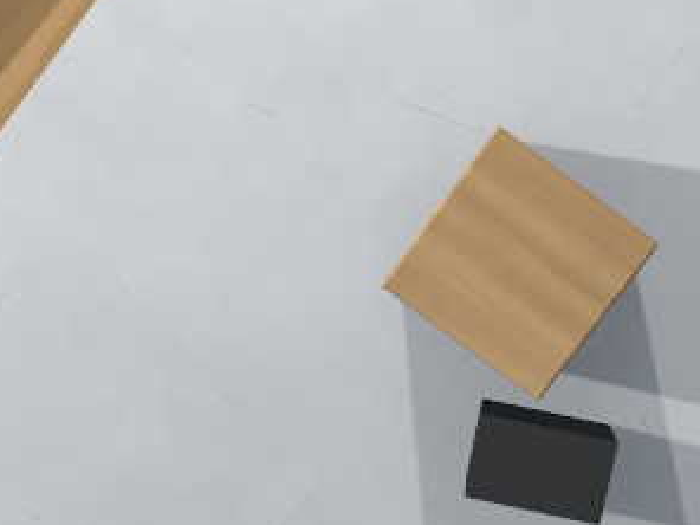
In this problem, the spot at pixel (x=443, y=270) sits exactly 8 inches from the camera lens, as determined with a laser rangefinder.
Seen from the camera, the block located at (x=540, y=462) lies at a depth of 9 inches.
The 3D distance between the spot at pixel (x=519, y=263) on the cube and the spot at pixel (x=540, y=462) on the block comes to 2.4 inches.
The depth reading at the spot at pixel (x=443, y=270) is 8 inches.
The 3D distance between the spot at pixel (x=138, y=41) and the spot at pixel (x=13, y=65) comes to 1.4 inches.
